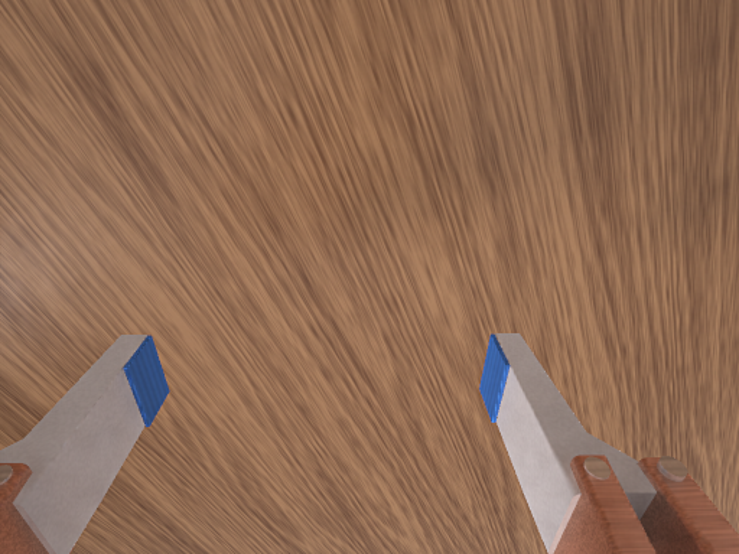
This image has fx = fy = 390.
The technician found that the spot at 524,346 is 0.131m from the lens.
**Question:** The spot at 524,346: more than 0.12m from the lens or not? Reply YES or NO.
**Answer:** YES

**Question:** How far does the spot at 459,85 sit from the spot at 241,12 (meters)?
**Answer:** about 0.086m

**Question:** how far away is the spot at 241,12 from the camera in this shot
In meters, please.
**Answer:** about 0.142m

